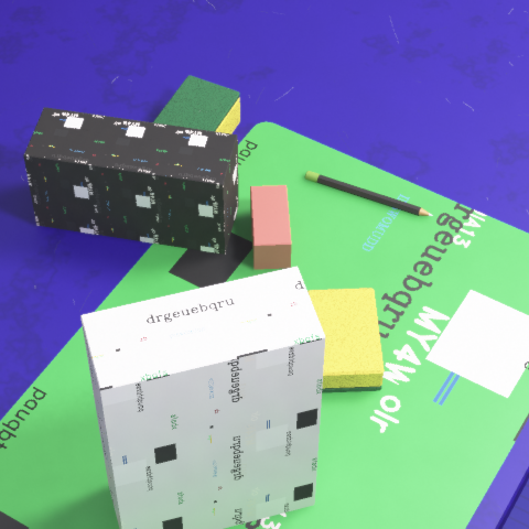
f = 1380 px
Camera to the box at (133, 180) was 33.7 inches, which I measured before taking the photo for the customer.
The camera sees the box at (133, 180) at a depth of 33.7 inches.
